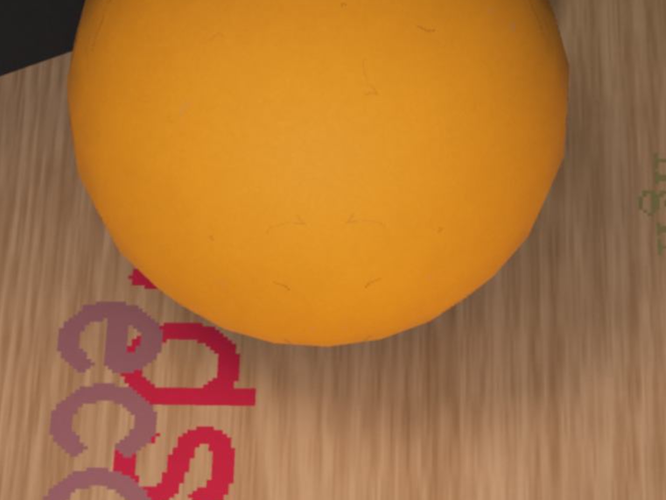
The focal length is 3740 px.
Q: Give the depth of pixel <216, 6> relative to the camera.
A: About 54.9 cm.
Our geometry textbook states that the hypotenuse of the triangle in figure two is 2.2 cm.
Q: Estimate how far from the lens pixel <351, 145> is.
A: It's roughly 54.4 cm from the lens.
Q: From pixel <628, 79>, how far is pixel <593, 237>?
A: About 3.6 cm apart.
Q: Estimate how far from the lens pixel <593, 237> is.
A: It's 60.9 cm away.
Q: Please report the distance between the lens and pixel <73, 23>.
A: Pixel <73, 23> sits about 63.3 cm away.
